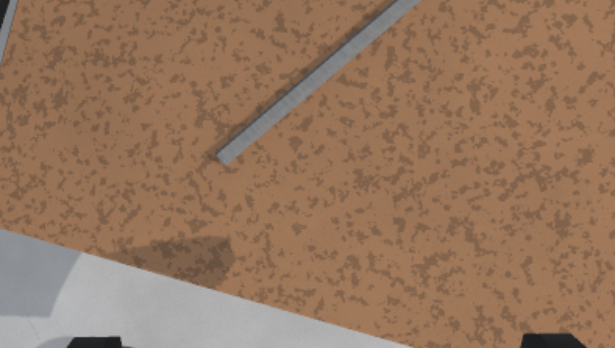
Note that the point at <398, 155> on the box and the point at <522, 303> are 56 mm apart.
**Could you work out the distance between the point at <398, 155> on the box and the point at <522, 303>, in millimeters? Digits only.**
56

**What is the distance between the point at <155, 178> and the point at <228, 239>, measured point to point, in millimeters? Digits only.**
31

